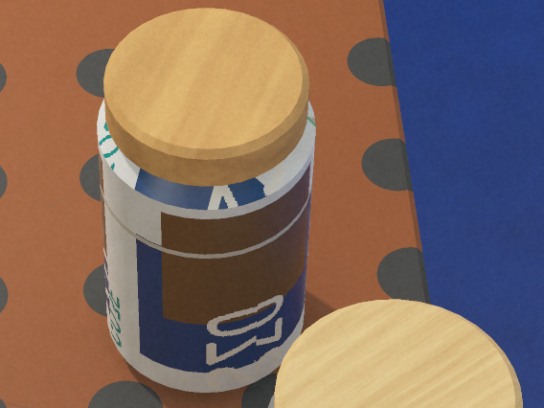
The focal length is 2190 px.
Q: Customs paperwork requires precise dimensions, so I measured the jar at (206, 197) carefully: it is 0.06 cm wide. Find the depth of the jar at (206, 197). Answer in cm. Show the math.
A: 0.06 cm can't be right, so I'll go by the picture.
Actual size ≈ 5.9 cm
Endpoints: (102, 205), (310, 194)
Size in the image = √((310 - 102)² + (205 - 194)²) = 208 px
Depth = focal length × actual size / size in the image = 2190 × 5.9 / 208 = 62.1 cm
